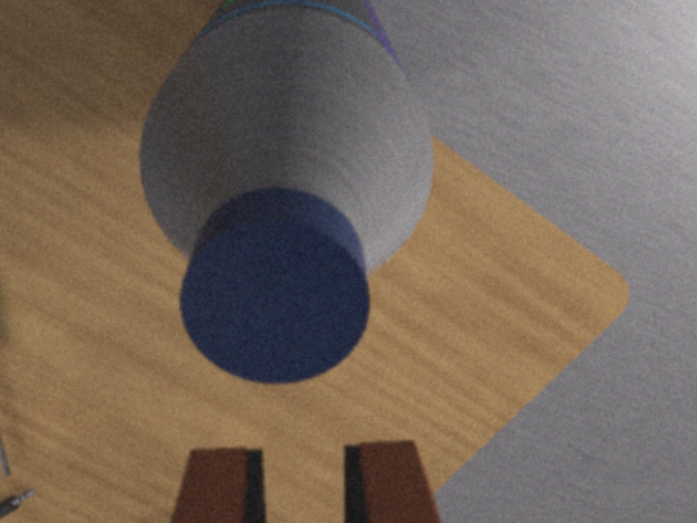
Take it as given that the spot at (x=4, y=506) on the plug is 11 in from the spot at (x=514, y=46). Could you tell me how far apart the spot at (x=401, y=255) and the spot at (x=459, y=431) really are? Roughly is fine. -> 3 in
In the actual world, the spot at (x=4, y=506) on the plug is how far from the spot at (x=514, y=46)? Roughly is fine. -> 11 in
